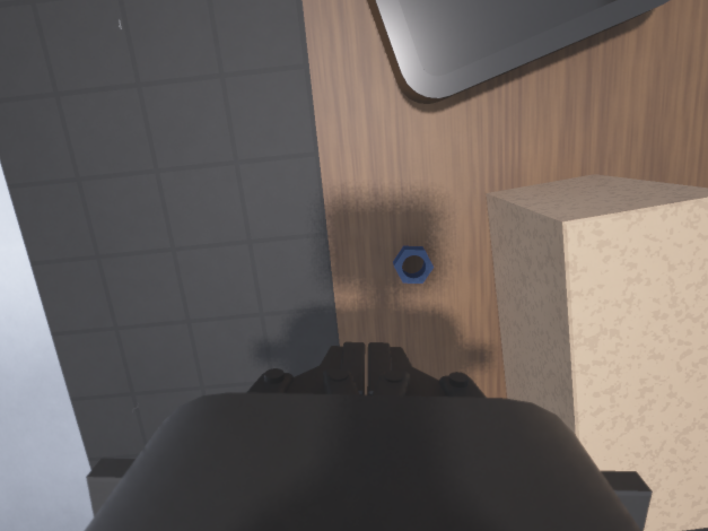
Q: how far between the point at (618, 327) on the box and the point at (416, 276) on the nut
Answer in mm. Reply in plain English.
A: Around 93mm.
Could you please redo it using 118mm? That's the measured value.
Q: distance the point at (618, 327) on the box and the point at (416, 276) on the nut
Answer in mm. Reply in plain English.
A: I get 118mm.
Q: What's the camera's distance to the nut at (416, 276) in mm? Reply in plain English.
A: The depth is 271mm.
